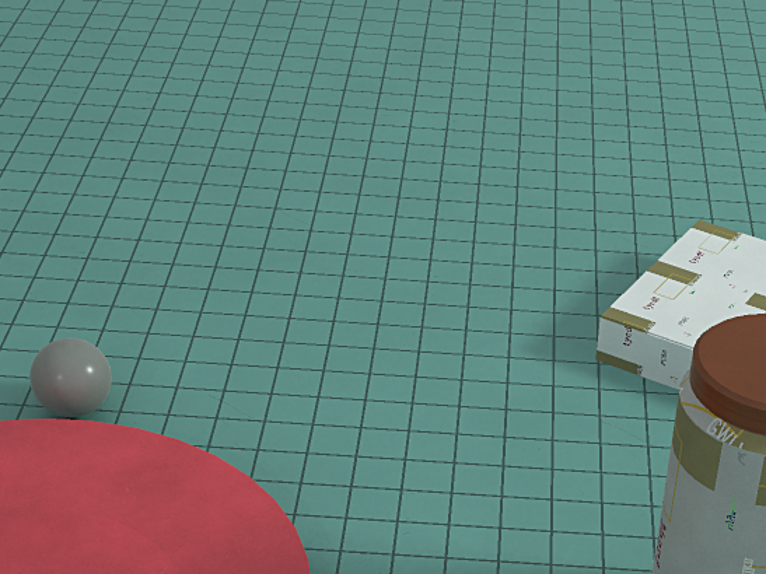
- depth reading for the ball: 83.2cm
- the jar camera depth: 66.8cm
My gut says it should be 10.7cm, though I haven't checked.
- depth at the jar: 66.8cm
